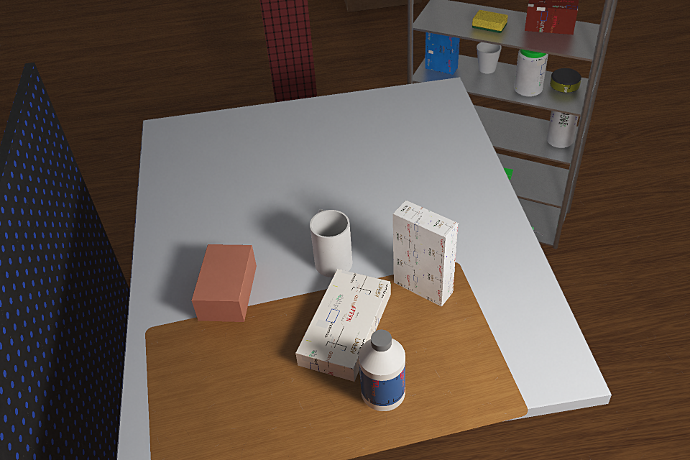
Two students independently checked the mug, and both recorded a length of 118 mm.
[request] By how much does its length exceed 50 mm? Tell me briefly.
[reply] Going by the figure you gave, it's 68 mm.
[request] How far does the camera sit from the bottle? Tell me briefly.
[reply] The depth is 1043 mm.
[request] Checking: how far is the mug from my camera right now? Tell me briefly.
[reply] 1257 mm.
